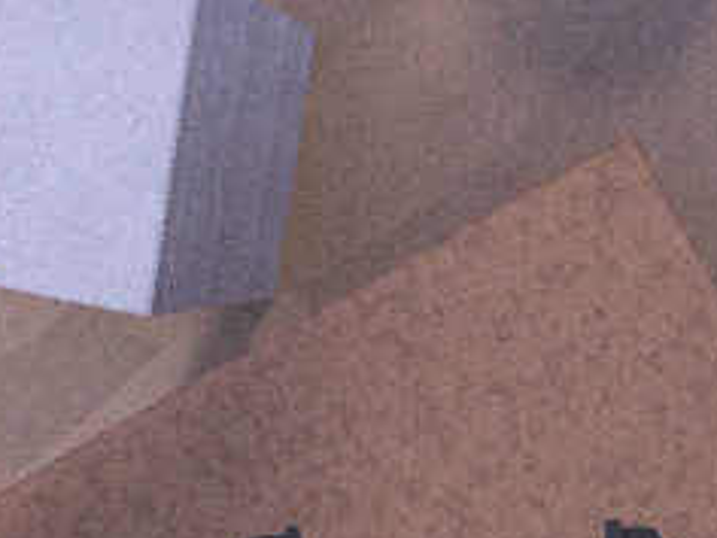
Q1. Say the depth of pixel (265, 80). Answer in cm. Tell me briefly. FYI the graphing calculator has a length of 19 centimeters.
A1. Its depth is about 24.8 centimeters.

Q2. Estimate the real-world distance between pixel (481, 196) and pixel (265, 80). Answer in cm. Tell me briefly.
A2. Around 5.9 centimeters, point to point.

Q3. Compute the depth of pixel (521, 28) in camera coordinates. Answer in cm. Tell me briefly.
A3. Looks like 25.6 centimeters.

